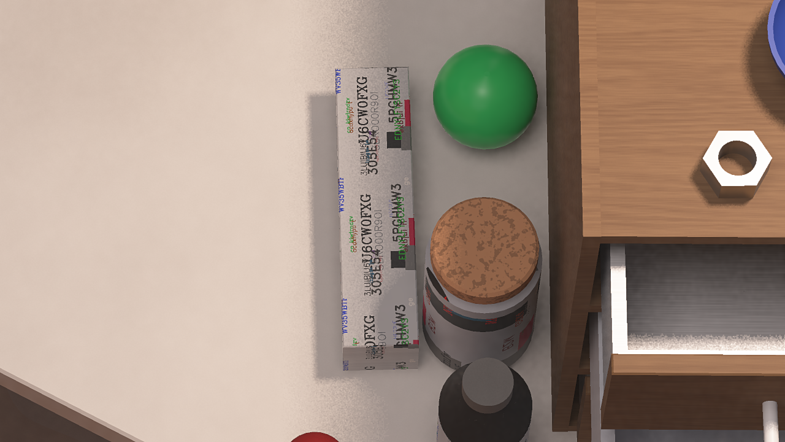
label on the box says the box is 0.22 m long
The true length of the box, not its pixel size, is 0.22 m.
